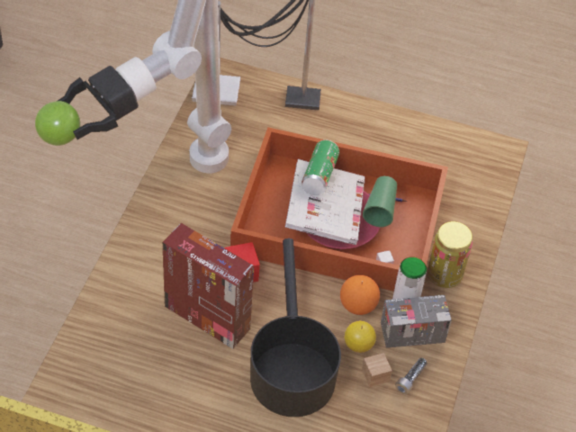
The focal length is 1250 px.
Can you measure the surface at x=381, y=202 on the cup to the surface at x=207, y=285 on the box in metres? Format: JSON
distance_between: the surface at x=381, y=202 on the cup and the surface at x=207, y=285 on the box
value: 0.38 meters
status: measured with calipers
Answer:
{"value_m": 0.38}
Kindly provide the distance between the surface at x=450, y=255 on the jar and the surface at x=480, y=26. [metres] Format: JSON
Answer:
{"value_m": 1.53}
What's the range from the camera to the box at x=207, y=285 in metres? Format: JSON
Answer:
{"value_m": 1.99}
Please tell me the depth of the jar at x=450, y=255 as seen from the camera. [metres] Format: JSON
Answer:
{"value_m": 2.1}
